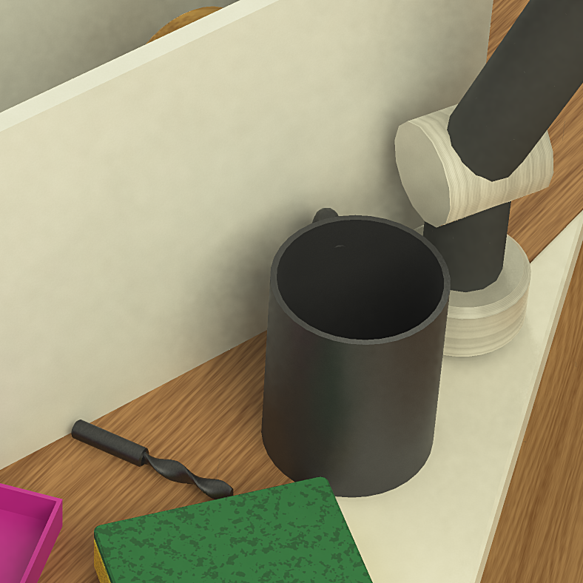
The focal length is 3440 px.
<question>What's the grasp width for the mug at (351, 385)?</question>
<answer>0.08 m</answer>
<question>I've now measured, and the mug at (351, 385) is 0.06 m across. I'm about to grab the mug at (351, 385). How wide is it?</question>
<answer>0.06 m</answer>
